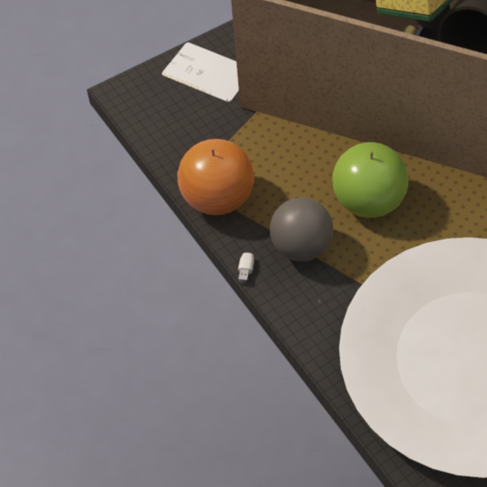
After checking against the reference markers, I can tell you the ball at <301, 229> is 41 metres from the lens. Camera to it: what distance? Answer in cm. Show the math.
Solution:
41 metres can't be right, so I'll go by the picture.
Physical span ~ 5.9 cm
Opposite edges: (270, 229), (333, 229)
Span in the image = 333 - 270 = 63 px
Focal length ~ 1280 px
Distance = focal length * physical span / span in the image = 1280 * 5.9 / 63 = 119.9 cm
